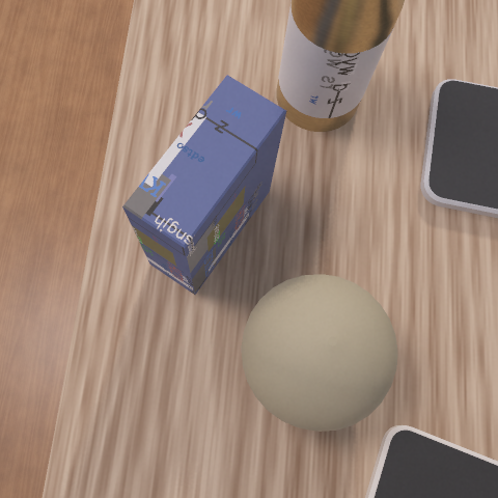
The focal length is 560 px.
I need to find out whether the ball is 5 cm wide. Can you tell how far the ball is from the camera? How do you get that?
Real span ≈ 6.3 cm
Endpoints: (263, 296), (375, 408)
Span in the image = √((375 - 263)² + (408 - 296)²) = 158 px
Distance = focal length × real span / span in the image = 560 × 6.3 / 158 = 22.3 cm
